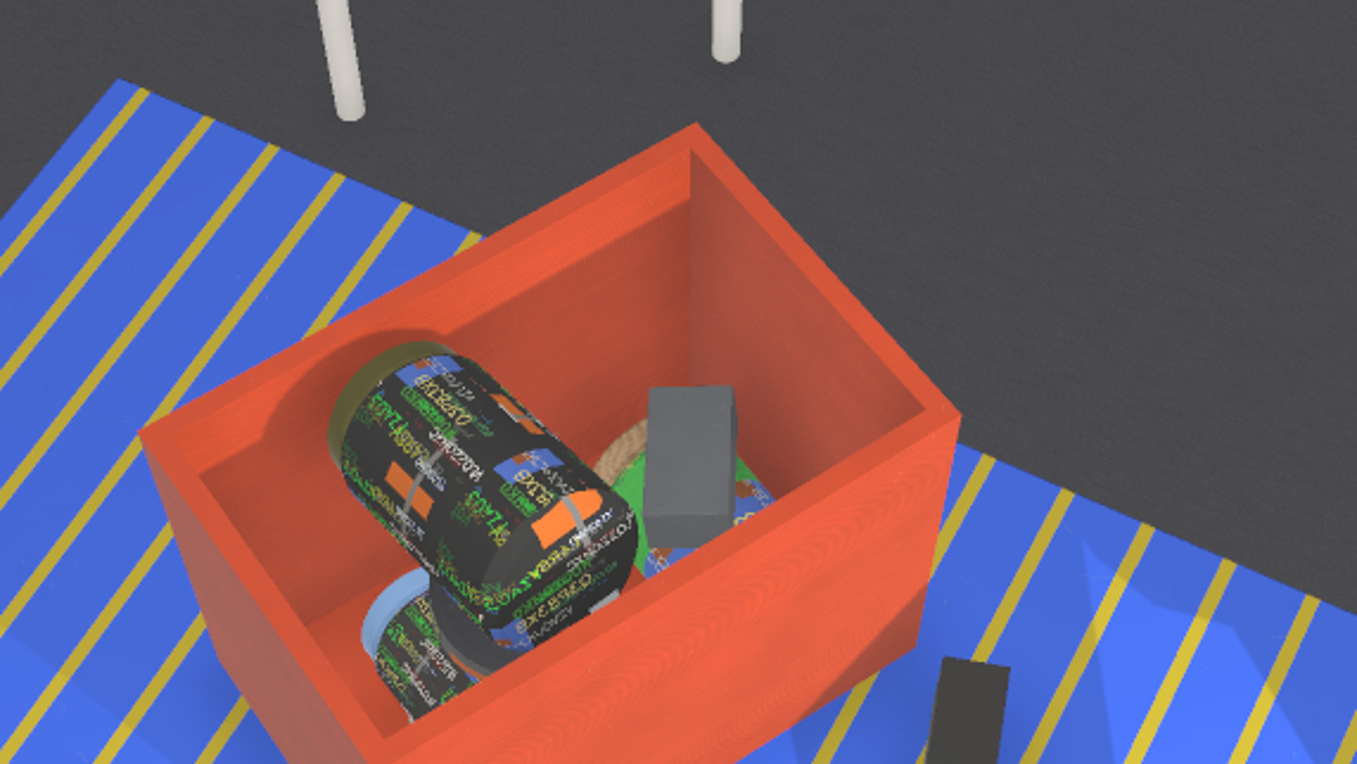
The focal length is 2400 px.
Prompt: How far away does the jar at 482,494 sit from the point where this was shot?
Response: 101.7 cm

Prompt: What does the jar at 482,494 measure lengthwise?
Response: 15.5 cm

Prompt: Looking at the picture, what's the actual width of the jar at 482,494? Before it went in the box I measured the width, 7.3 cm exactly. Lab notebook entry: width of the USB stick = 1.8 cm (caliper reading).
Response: 7.3 cm

